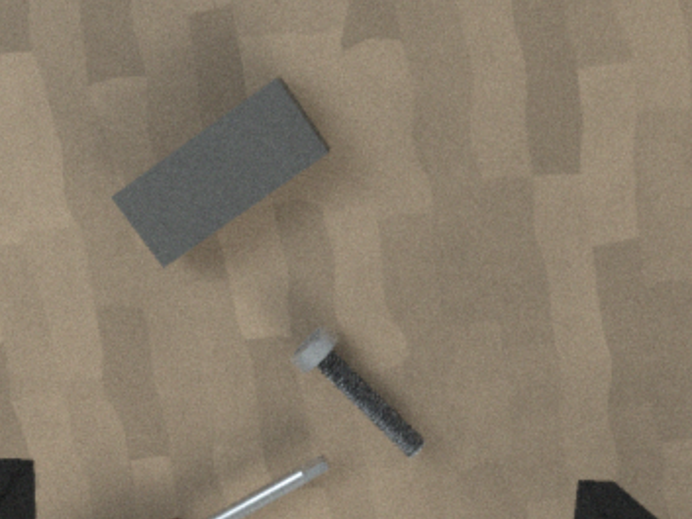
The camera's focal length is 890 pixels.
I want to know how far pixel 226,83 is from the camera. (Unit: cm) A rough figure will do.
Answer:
around 32 centimetres
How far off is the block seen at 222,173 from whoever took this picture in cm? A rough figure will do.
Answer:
around 31 centimetres
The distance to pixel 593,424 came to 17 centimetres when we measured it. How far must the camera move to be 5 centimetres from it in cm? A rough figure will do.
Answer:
12 centimetres
